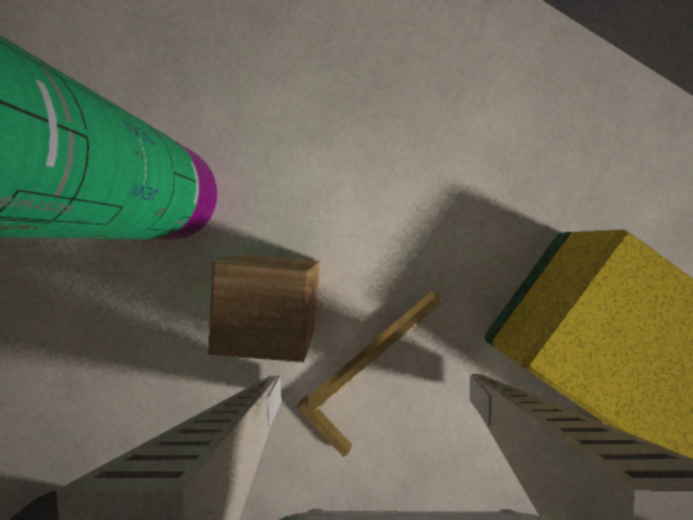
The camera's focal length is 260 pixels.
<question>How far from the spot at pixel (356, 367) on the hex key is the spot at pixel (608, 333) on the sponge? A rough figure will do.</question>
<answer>10 cm</answer>
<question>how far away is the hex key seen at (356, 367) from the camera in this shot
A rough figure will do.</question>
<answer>12 cm</answer>
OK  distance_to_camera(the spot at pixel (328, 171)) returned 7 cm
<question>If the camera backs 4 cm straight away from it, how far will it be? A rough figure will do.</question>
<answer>11 cm</answer>
